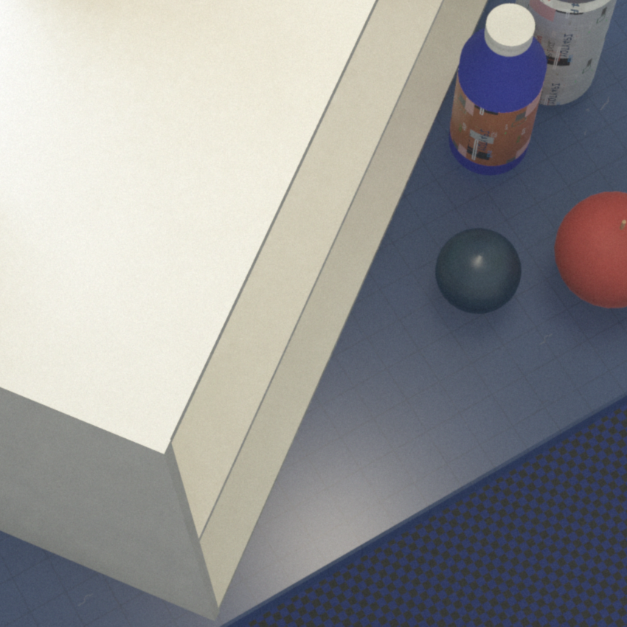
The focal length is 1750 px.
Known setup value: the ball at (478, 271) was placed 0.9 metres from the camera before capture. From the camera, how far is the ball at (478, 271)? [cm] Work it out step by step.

Distance = 90.0 cm (given)
Answer: 90.0 cm
